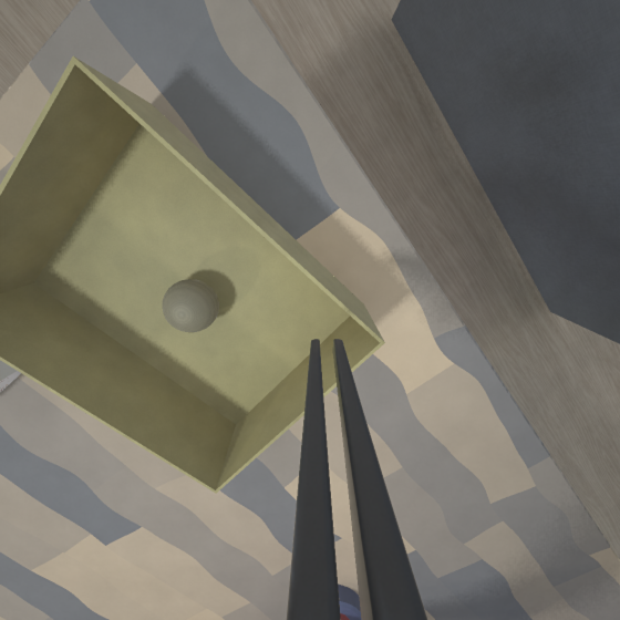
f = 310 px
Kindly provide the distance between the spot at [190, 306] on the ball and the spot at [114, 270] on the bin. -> 8.2 cm
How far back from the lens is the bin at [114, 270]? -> 24 cm
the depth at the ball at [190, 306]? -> 21.1 cm
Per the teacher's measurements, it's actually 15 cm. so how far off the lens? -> 15 cm
